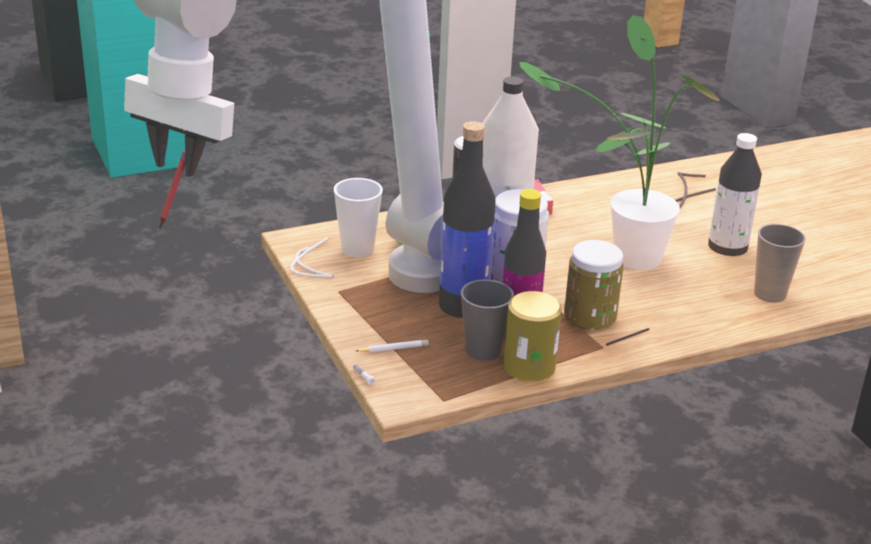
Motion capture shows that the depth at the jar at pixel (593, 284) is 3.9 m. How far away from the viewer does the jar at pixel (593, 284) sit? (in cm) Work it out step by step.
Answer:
Depth ≈ 390.0 cm (your figure)
So the depth is 390.0 cm.
